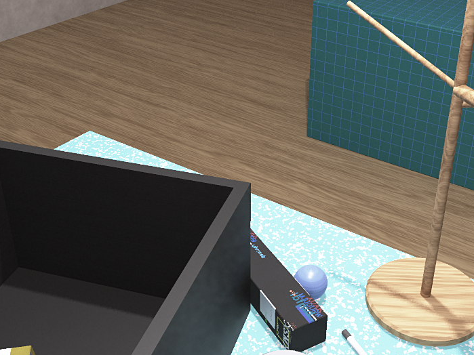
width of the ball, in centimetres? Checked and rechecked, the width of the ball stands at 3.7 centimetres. 3.7 centimetres
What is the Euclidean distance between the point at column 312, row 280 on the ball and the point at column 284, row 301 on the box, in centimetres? 5 centimetres
